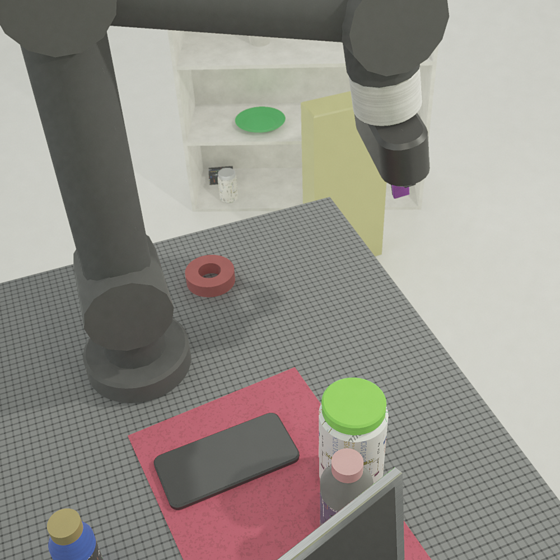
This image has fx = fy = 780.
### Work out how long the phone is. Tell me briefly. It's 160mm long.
160mm, going by the figure you gave.

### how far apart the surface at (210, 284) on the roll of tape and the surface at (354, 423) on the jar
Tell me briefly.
Straight line: 408mm.

